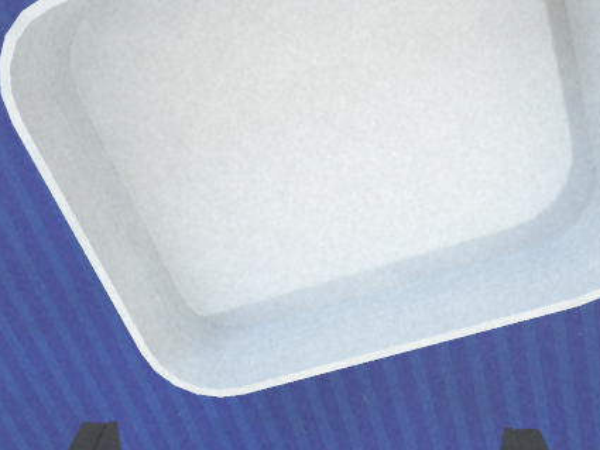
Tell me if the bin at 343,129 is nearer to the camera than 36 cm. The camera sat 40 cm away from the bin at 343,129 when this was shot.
No.
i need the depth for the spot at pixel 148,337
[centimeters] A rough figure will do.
39 cm.
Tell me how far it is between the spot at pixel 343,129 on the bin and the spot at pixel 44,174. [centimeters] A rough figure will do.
19 cm.
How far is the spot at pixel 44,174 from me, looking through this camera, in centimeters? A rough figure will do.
35 cm.
